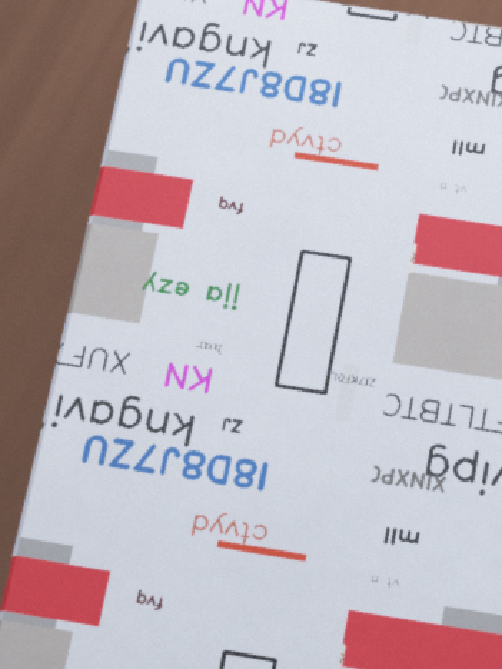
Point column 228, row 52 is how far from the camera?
50.8 cm

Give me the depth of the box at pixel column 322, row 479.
47.6 cm

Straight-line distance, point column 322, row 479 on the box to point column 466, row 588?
3.1 cm

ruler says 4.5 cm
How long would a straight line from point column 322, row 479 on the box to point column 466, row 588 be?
4.5 cm

